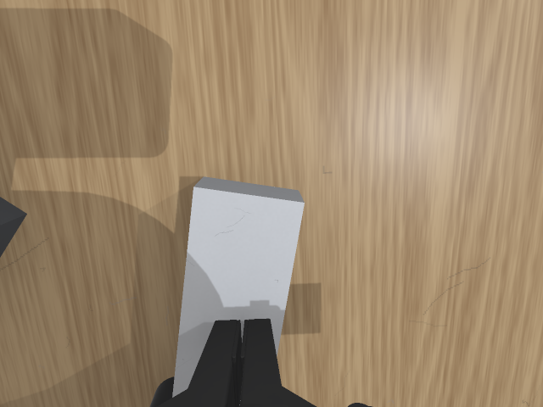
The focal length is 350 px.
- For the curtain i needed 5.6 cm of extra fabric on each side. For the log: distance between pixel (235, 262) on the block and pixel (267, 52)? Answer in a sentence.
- Pixel (235, 262) on the block and pixel (267, 52) are 5.5 cm apart.
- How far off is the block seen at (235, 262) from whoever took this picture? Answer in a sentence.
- The block seen at (235, 262) is at a depth of 9 cm.
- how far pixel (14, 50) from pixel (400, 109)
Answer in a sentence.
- The straight-line distance between pixel (14, 50) and pixel (400, 109) is 10.1 cm.
